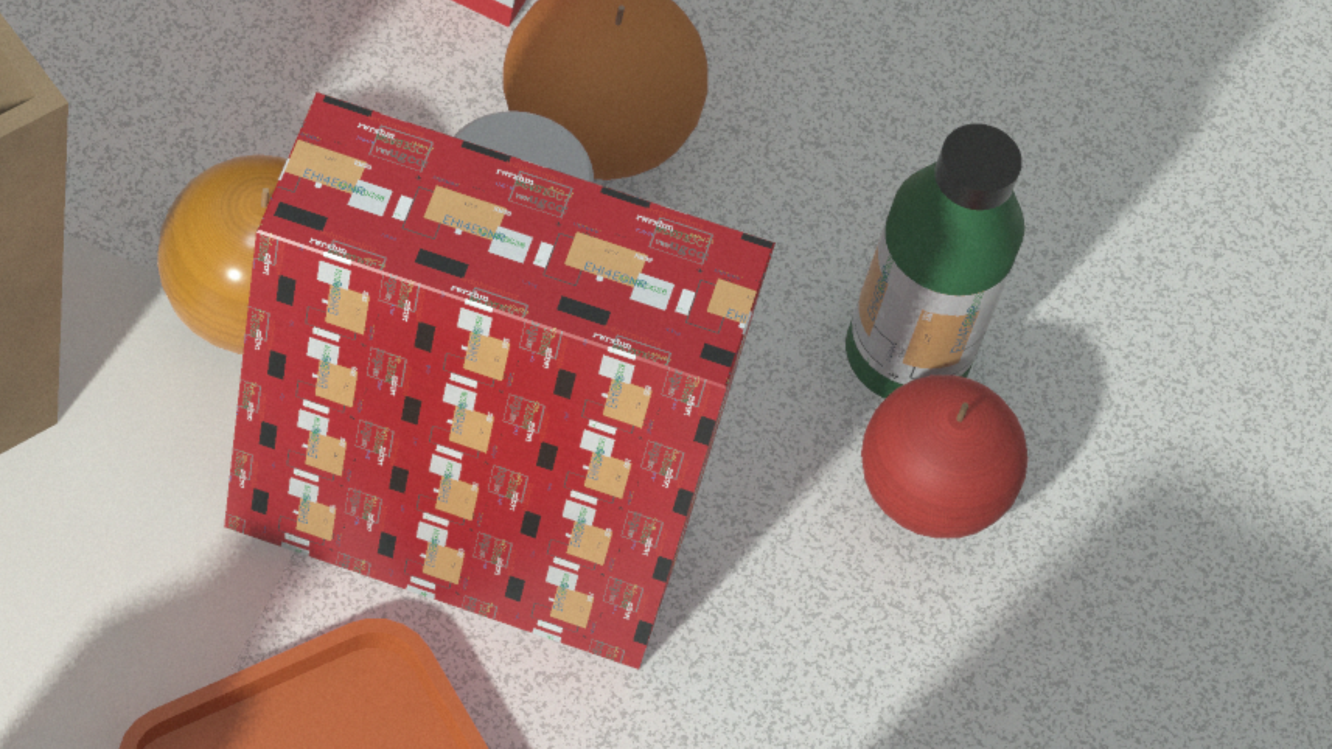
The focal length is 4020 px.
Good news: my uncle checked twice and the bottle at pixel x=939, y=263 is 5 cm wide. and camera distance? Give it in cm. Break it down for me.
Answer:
Real size = 5.0 cm (as stated)
Opposite edges: (879, 239), (1003, 287)
Size in the image = sqrt((1003 - 879)**2 + (287 - 239)**2) = 133 px
Distance = focal length * real size / size in the image = 4020 * 5.0 / 133 = 151.1 cm
